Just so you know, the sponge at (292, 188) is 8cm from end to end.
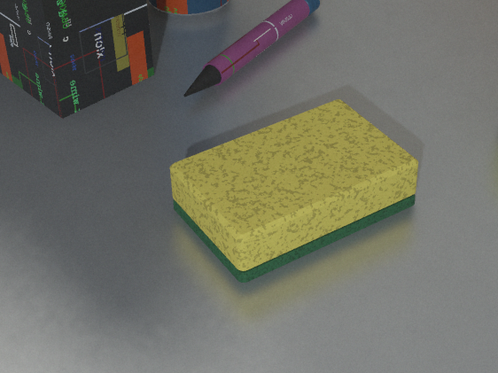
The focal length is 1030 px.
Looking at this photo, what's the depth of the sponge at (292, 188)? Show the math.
True size = 8.0 cm (given)
Edges: (193, 230), (391, 139)
Apparent size = sqrt((391 - 193)**2 + (230 - 139)**2) = 218 px
Distance = focal length * true size / apparent size = 1030 * 8.0 / 218 = 37.8 cm
